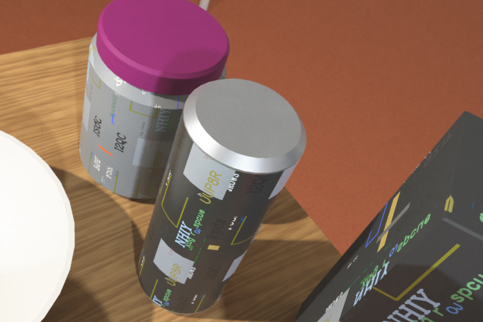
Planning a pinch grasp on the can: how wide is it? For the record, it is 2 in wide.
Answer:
2 in
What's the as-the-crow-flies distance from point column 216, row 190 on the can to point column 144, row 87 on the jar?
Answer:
~3.4 in
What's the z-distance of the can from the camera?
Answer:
~9 in
